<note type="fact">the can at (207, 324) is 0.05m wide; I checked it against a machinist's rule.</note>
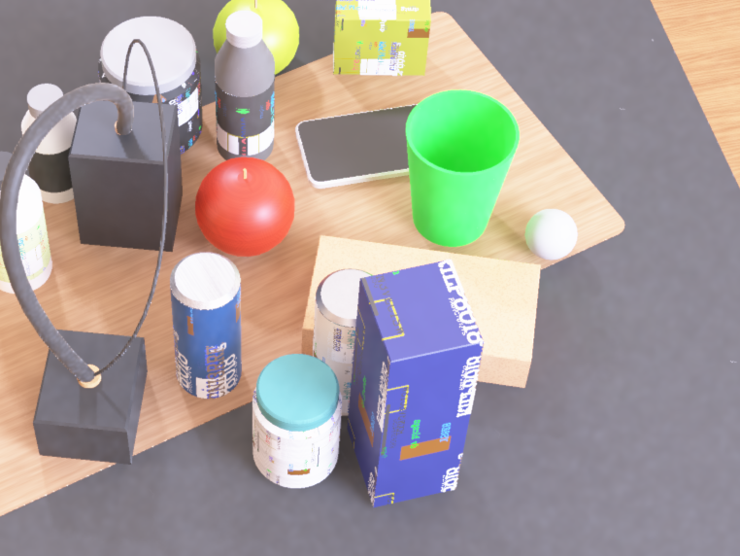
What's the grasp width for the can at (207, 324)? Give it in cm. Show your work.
True size = 5.0 cm (given)
There's nothing to calculate: the width is 5.0 cm.
